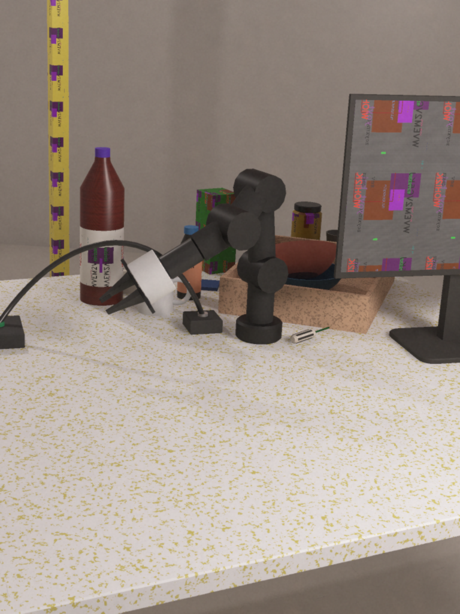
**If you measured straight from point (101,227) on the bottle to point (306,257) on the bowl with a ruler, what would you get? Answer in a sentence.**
Point (101,227) on the bottle and point (306,257) on the bowl are 43 centimetres apart.

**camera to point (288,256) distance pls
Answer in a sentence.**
In camera coordinates, point (288,256) has a depth of 201 centimetres.

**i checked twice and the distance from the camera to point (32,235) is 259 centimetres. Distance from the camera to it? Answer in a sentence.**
Seen from the camera, point (32,235) lies at a depth of 259 centimetres.

